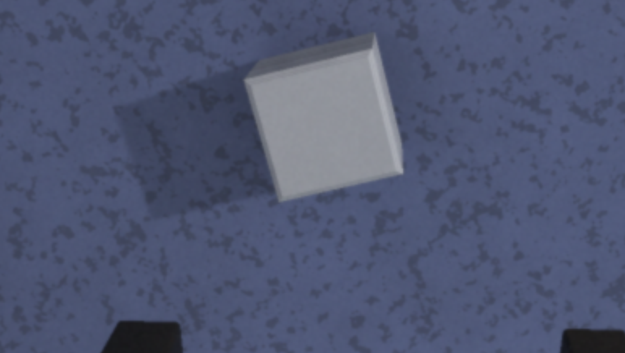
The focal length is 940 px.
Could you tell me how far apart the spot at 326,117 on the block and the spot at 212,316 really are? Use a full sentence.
A straight line from the spot at 326,117 on the block to the spot at 212,316 would be 82 mm long.

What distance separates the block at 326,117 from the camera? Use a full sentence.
In camera coordinates, the block at 326,117 has a depth of 223 mm.

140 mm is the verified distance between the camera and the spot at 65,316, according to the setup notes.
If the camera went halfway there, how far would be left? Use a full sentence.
Going by the figure you gave, it's 70 mm.

